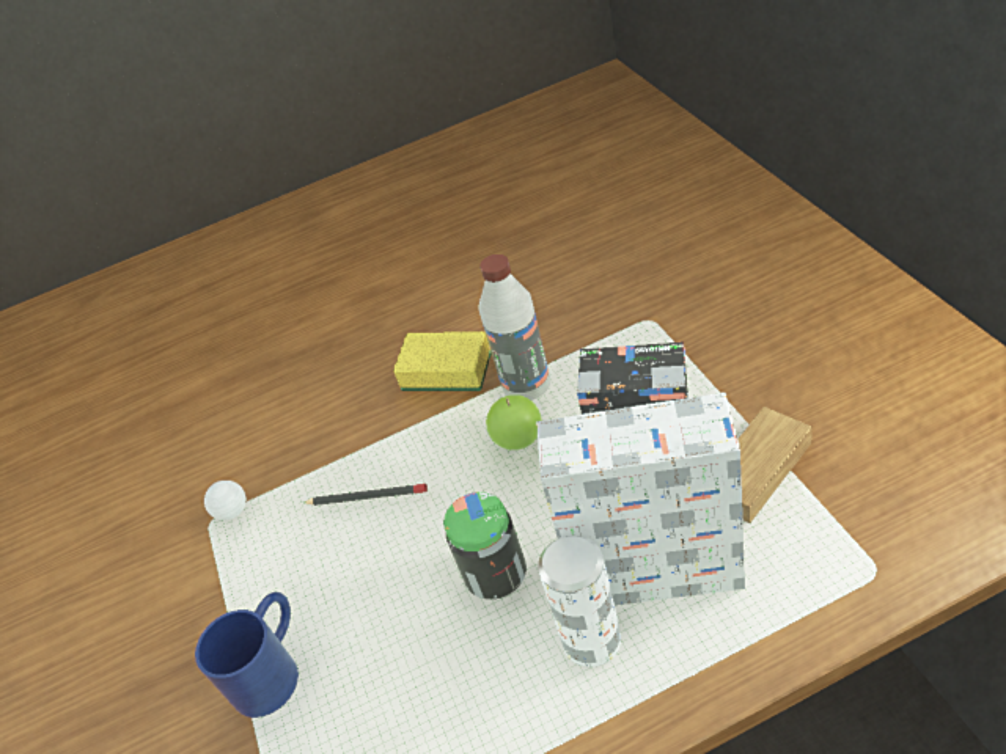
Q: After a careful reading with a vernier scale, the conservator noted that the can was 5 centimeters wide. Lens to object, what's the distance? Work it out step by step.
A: Real size ≈ 5.0 cm (as stated)
Edges: (552, 610), (611, 592)
Size in the image = √((611 - 552)² + (610 - 592)²) = 62 px
Focal length ≈ 930 px
Distance from the camera = focal length × real size / size in the image = 930 × 5.0 / 62 = 75.0 cm
